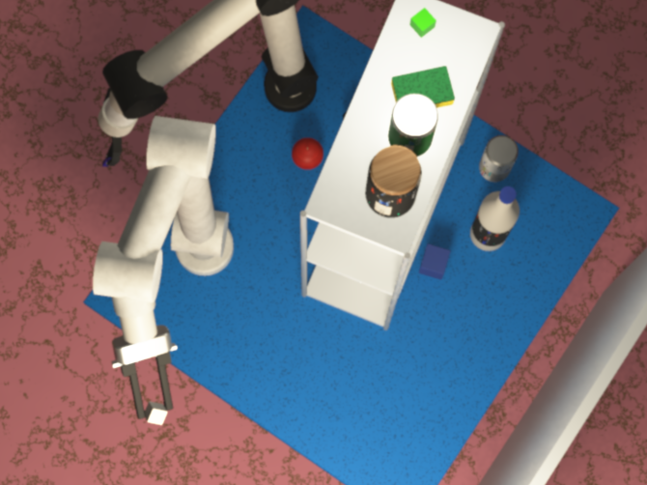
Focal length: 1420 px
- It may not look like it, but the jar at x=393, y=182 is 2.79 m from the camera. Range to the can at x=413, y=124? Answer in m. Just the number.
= 2.86
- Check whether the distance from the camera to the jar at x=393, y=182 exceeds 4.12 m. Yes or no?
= no
